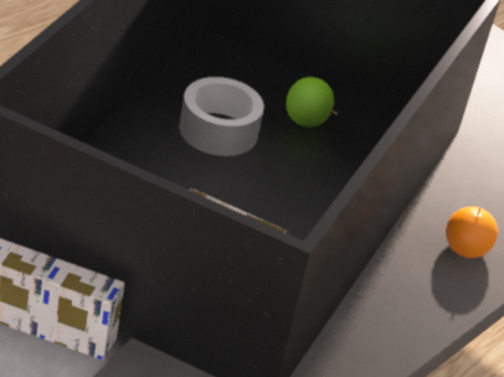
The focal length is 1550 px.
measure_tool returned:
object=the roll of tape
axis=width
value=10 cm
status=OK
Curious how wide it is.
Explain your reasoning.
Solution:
Actual size = 10.0 cm (your figure)
No estimate is needed, so the answer is 10.0 cm.
